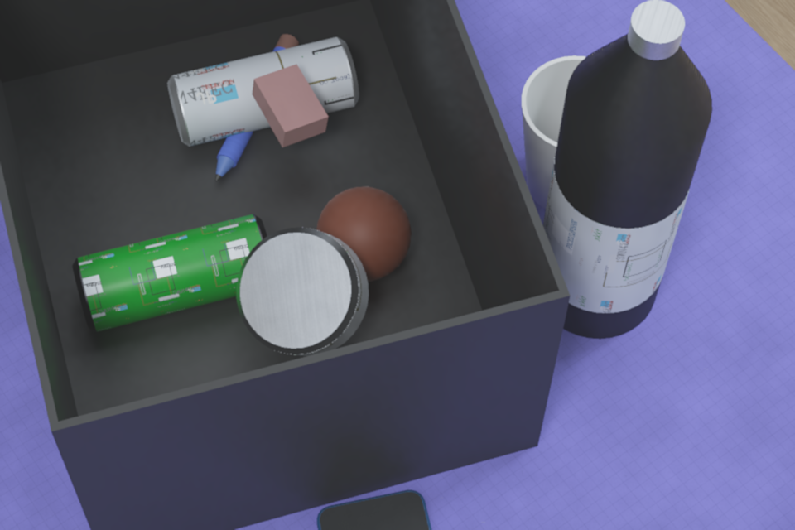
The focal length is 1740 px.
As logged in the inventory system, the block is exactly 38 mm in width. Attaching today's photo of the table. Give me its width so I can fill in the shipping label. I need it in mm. 38 mm
